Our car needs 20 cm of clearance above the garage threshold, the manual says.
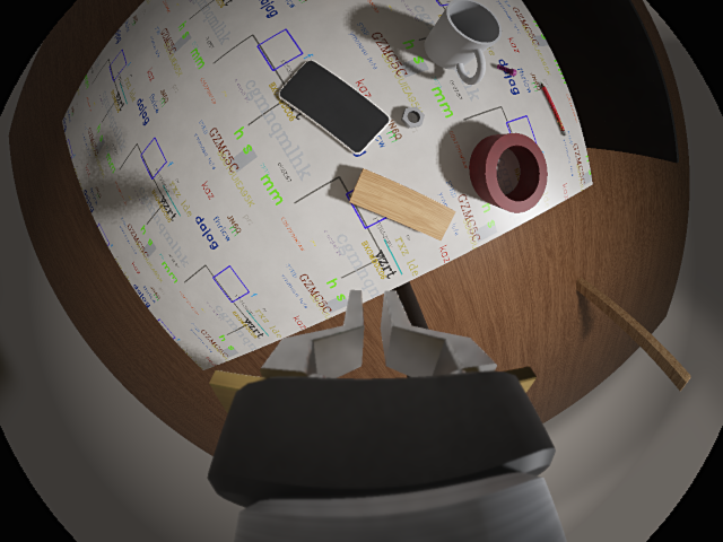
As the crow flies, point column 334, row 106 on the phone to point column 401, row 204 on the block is 15.3 cm.
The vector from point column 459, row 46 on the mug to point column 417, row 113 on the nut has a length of 10.6 cm.
